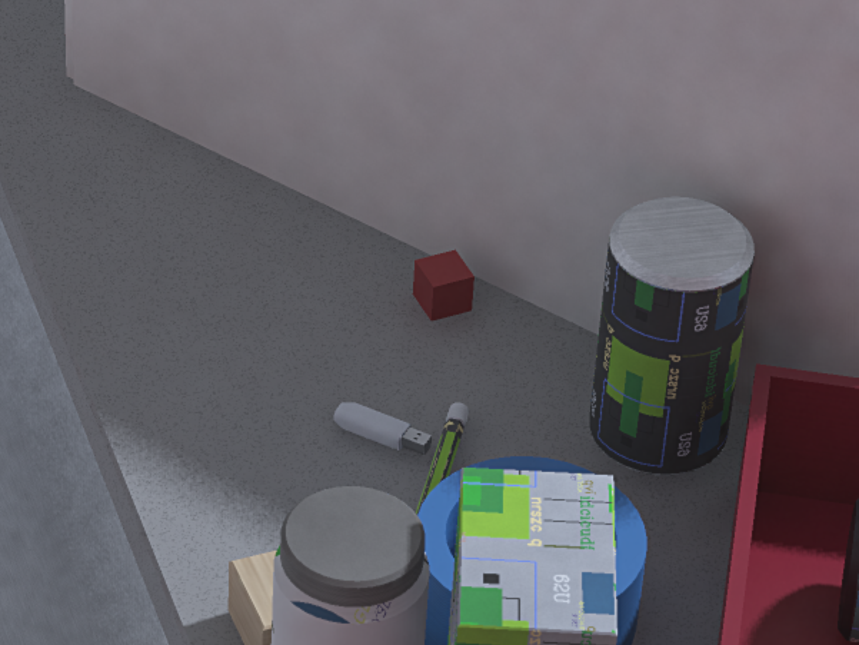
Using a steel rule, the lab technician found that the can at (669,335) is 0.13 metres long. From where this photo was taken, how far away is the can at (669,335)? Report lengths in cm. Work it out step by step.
True size ~ 13.0 cm, as given
Edges: (649, 474), (688, 198)
Size in the image = sqrt((688 - 649)**2 + (474 - 198)**2) = 279 px
Focal length ~ 3470 px
Depth = focal length * true size / size in the image = 3470 * 13.0 / 279 = 161.7 cm
